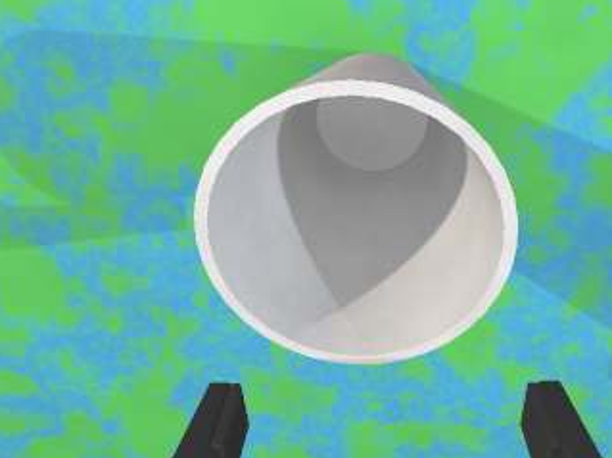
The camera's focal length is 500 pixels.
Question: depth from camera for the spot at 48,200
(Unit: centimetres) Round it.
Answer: 25 cm.

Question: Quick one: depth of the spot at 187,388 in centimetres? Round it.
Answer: 30 cm.

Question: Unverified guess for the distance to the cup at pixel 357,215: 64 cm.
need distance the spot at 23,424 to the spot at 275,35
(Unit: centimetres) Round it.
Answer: 29 cm.

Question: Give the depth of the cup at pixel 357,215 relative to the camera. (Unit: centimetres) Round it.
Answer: 18 cm.

